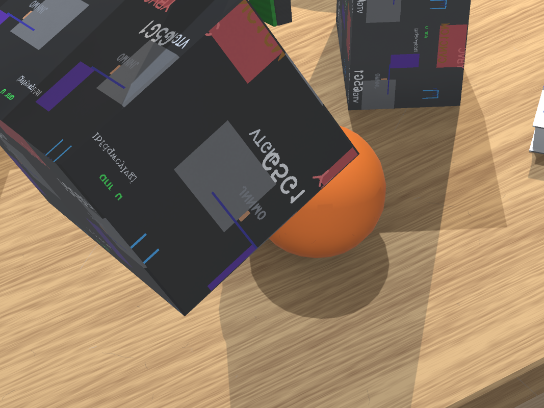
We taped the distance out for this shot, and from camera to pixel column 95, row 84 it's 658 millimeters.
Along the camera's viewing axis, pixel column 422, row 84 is 1271 millimeters out.
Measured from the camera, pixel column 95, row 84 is 658 millimeters away.
